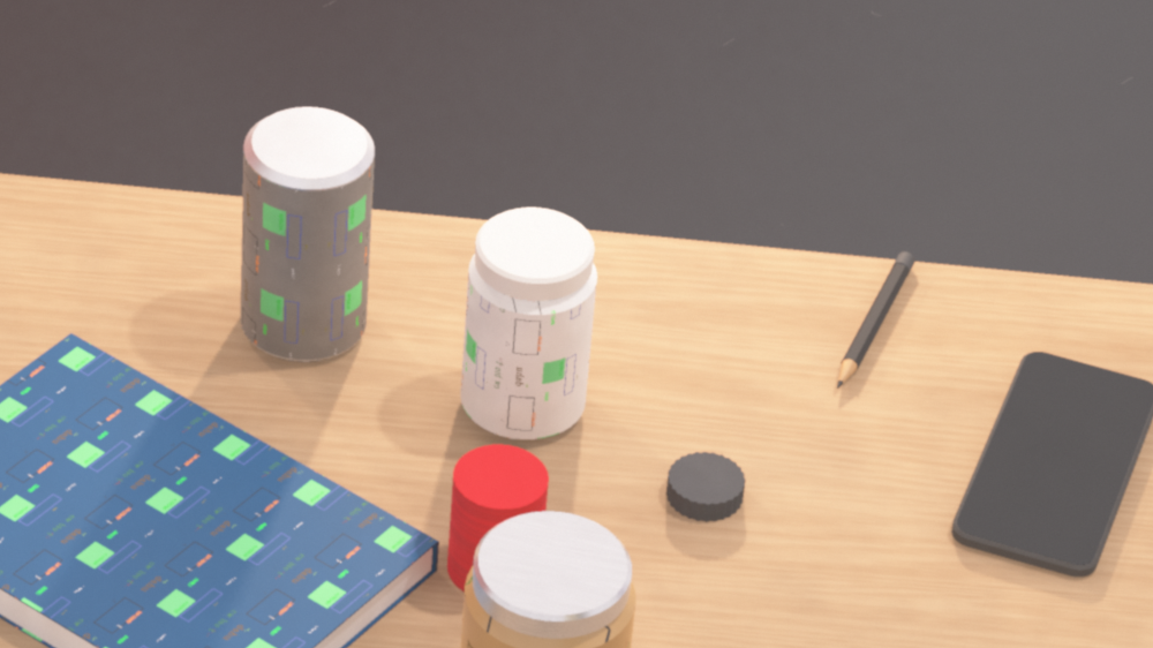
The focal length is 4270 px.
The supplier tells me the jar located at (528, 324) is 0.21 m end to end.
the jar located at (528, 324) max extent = 0.21 m
